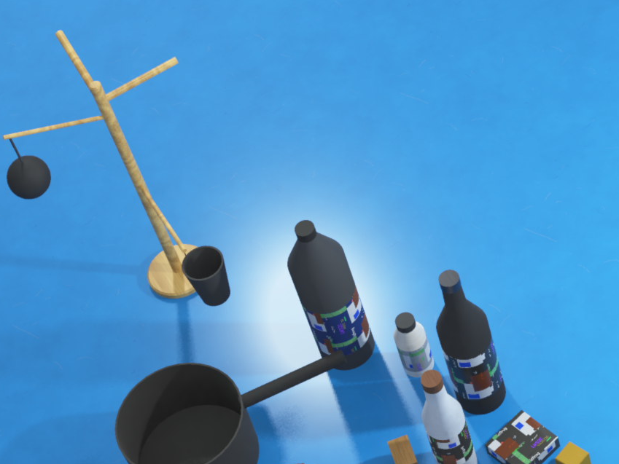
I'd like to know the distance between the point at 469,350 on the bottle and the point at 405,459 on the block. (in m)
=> 0.2 m.
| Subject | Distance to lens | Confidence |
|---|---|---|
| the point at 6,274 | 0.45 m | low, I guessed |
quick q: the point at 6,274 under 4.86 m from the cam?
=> Yes.
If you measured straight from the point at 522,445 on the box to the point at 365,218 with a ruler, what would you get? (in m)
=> 0.54 m.
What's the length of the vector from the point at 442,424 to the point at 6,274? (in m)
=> 0.92 m.
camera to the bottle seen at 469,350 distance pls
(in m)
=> 2.93 m.
